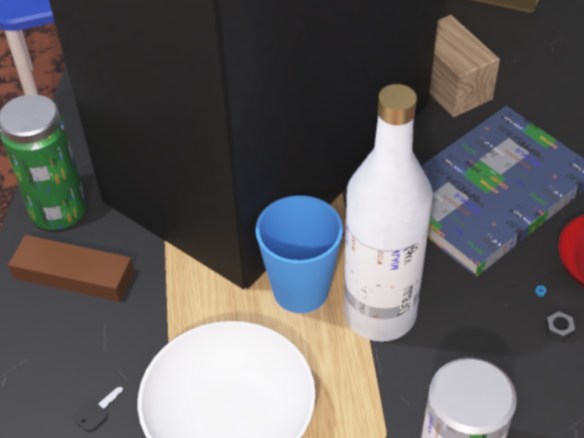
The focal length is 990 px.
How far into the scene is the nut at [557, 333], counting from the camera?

About 98.4 centimetres.

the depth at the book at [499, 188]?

About 110.3 centimetres.

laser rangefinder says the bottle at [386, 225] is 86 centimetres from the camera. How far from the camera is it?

86 centimetres.

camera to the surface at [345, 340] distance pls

About 100.4 centimetres.

